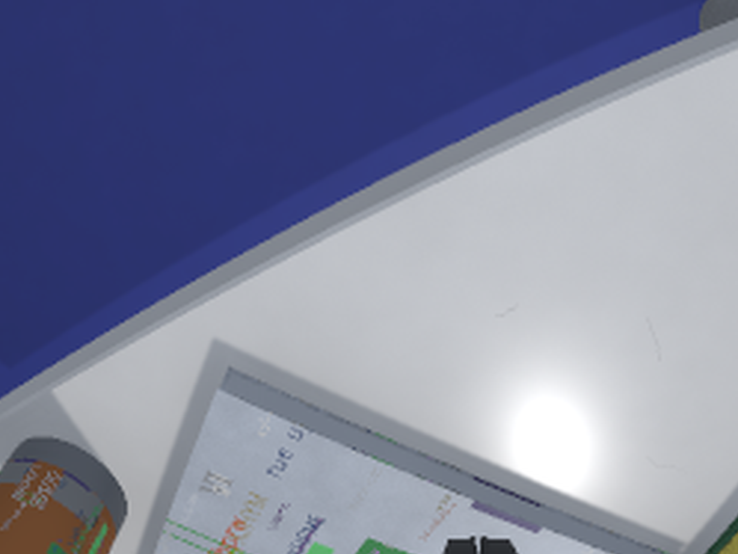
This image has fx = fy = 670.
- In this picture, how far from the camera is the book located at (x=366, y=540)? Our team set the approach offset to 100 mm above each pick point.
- 247 mm.
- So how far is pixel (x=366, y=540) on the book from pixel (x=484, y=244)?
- 126 mm.
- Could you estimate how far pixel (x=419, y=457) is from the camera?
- 241 mm.
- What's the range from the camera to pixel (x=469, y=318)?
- 214 mm.
